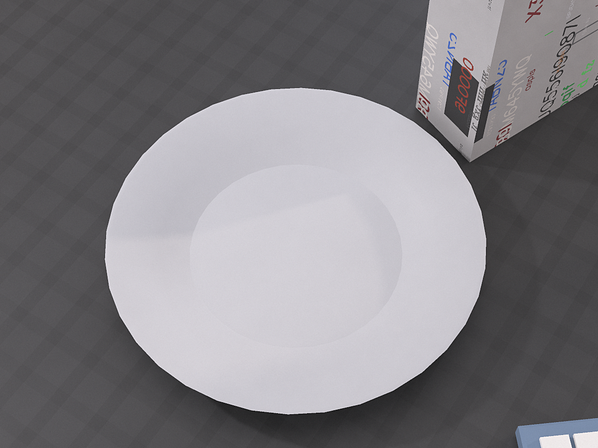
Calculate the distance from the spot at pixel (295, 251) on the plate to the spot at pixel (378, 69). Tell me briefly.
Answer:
I'd say 16.3 centimetres.
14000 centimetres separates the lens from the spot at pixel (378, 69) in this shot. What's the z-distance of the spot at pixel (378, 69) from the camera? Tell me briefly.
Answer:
14000 centimetres can't be right. It looks like about 73.6 centimetres.
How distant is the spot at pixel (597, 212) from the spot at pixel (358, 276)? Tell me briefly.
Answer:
Estimated: 16.4 centimetres.
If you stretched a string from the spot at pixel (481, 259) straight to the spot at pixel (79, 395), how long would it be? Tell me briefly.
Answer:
Roughly 25.3 centimetres in a straight line.
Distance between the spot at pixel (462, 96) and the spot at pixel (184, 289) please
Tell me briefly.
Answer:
The distance is about 21.4 centimetres.
